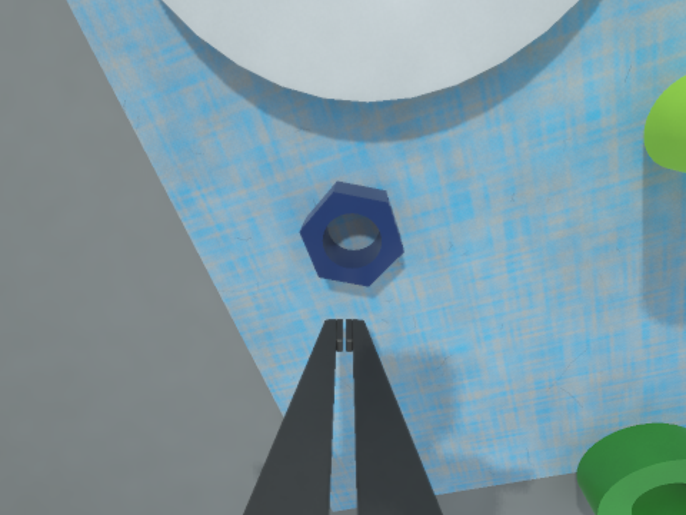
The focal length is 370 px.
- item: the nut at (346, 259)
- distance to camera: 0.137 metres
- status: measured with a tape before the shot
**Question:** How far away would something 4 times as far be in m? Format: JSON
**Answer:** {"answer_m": 0.548}

